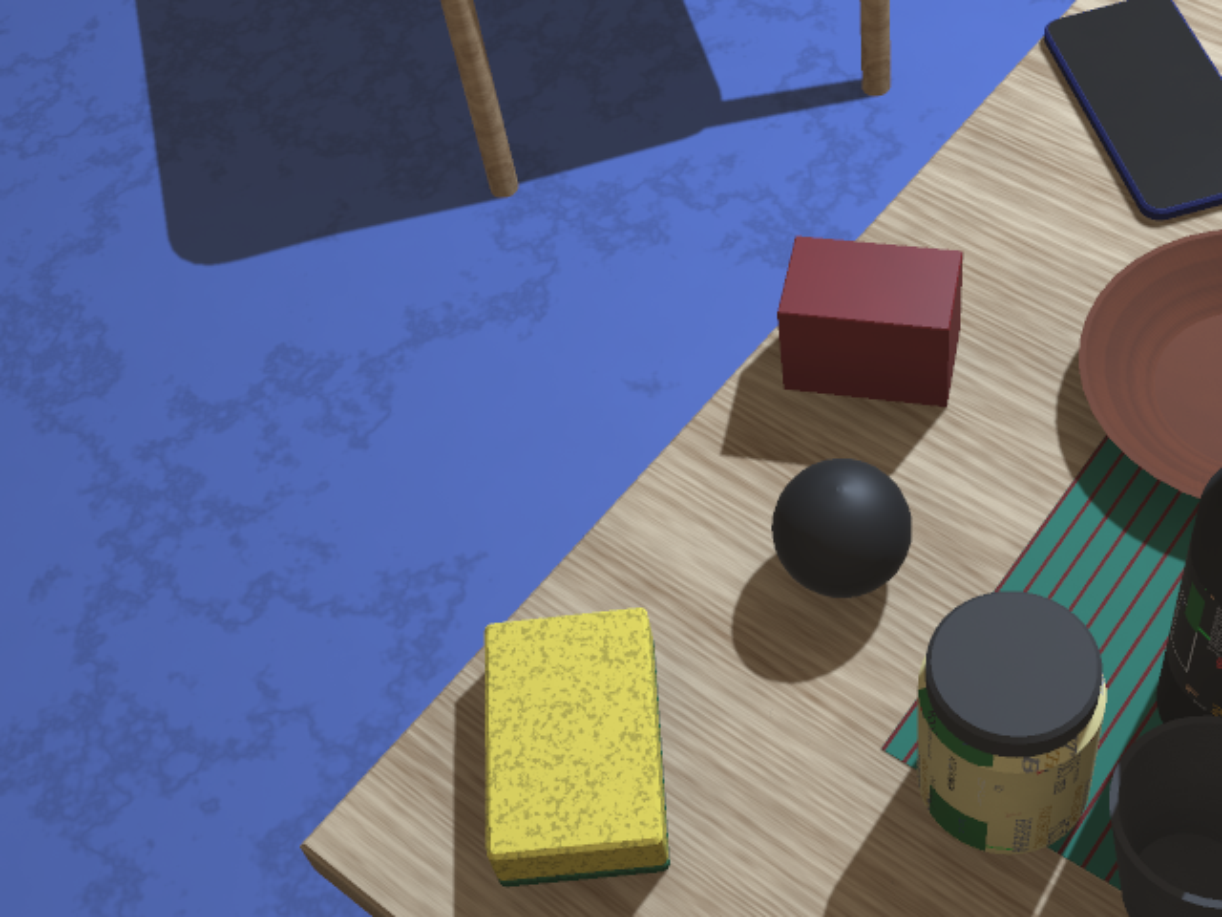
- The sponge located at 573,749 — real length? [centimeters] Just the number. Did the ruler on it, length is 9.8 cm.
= 9.8
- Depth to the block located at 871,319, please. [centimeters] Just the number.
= 72.8
